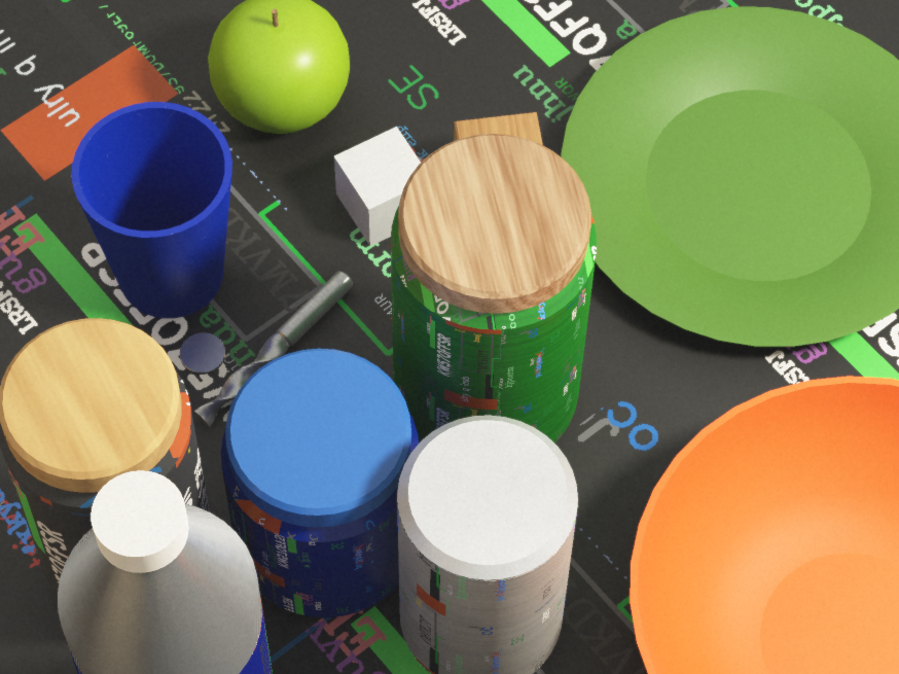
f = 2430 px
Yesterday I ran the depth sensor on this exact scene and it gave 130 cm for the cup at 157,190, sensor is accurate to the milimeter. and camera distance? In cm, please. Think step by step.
Distance ≈ 130.0 cm (as stated)
No estimate is needed, so the answer is 130.0 cm.
